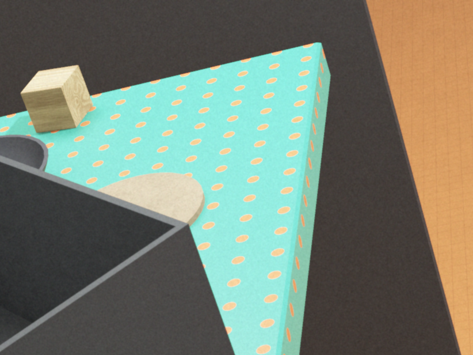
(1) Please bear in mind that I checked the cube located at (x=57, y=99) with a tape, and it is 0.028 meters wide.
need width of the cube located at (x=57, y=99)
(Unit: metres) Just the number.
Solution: 0.028
